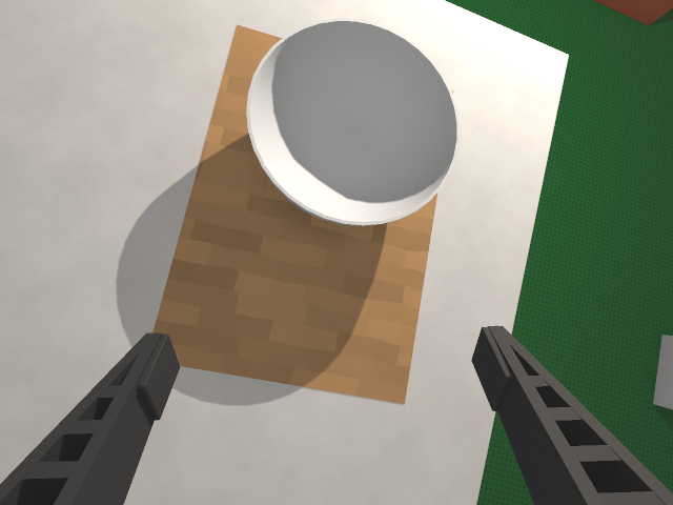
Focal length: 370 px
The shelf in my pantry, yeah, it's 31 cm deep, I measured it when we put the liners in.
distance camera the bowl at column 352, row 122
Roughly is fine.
Estimated at 42 cm.
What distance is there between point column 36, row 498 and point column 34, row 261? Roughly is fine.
My estimate is 35 cm.
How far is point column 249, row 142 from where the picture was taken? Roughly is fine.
About 40 cm from the camera.
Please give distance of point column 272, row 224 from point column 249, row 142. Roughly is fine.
Roughly 9 cm.
